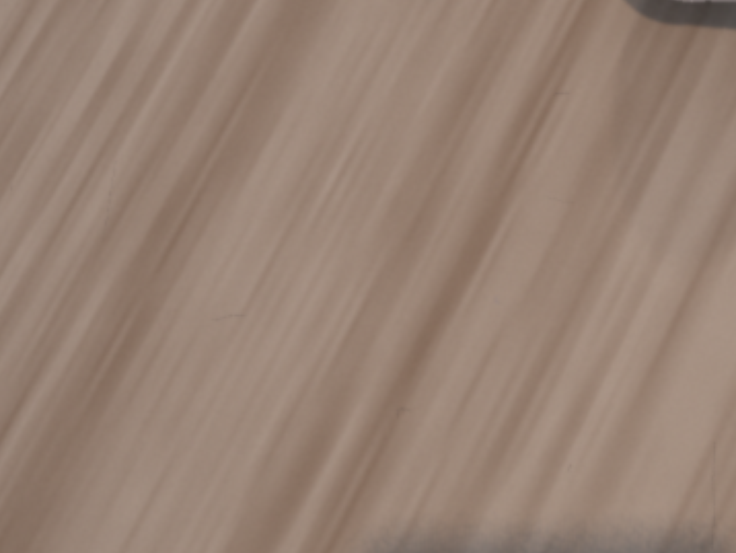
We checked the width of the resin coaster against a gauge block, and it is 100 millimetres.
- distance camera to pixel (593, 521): 221 millimetres
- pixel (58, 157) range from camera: 293 millimetres
